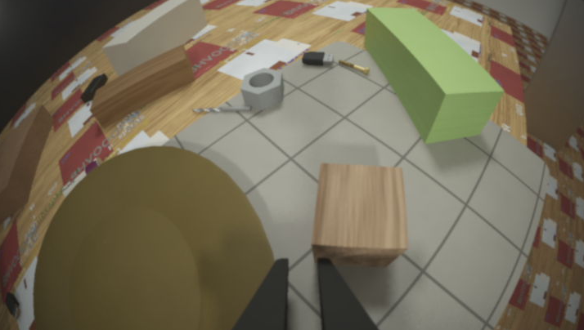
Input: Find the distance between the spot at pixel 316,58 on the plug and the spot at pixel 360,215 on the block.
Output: Straight-line distance, the spot at pixel 316,58 on the plug to the spot at pixel 360,215 on the block: 6.6 inches.
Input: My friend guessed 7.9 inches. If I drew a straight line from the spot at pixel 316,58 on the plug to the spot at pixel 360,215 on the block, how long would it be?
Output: Straight-line distance, the spot at pixel 316,58 on the plug to the spot at pixel 360,215 on the block: 6.6 inches.
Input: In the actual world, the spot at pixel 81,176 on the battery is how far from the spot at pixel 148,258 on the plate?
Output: From the spot at pixel 81,176 on the battery to the spot at pixel 148,258 on the plate it is 4.5 inches.
